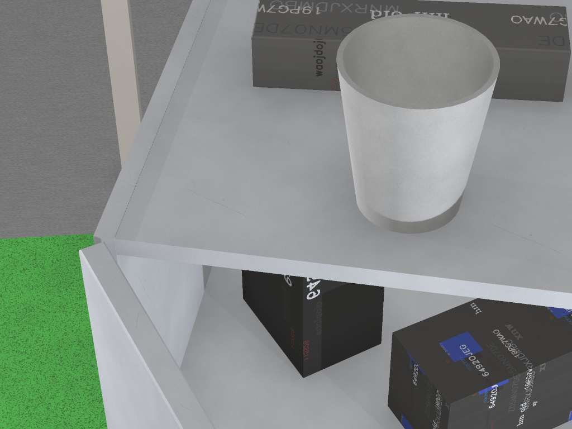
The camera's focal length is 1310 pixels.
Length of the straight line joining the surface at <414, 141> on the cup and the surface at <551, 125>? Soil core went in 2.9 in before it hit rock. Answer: 5.8 in
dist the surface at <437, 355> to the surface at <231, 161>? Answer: 7 in
